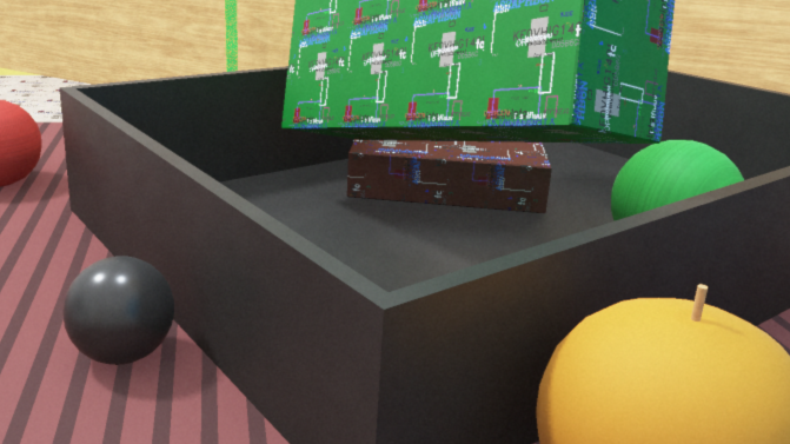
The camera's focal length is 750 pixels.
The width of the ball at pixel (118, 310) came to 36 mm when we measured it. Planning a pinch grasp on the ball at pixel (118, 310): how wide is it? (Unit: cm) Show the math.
True size = 3.6 cm (your figure)
Answer: 3.6 cm
